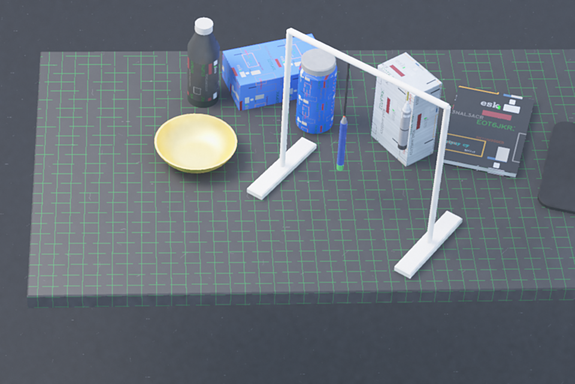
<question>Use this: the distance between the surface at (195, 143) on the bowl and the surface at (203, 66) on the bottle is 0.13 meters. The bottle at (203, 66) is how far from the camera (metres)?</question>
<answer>3.14 meters</answer>
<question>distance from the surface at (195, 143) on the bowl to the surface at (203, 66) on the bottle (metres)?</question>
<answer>0.13 meters</answer>
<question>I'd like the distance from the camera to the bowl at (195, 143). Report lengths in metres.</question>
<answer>3.13 meters</answer>
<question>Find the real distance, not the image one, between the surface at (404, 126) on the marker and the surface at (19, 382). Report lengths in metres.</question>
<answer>1.17 meters</answer>
